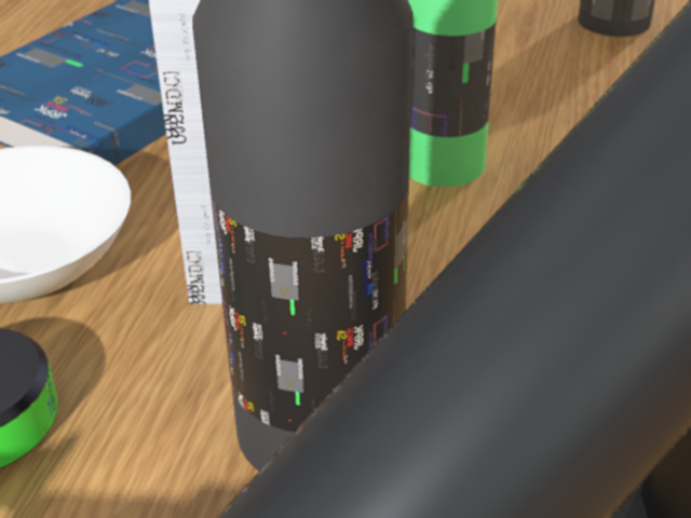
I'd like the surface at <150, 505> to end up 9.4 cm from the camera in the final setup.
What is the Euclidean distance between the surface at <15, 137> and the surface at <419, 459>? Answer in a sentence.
I'd say 63.7 cm.

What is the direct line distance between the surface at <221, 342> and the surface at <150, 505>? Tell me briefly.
Looks like 12.2 cm.

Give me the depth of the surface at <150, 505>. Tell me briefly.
Roughly 51.9 cm.

